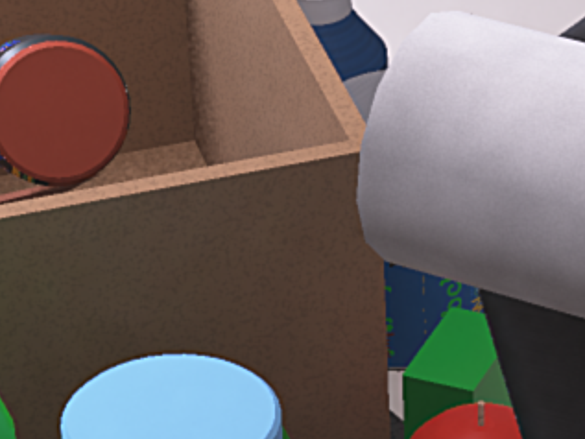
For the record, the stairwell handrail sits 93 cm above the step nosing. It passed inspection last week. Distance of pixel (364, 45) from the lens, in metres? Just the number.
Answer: 1.84
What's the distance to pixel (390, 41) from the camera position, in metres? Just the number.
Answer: 2.02
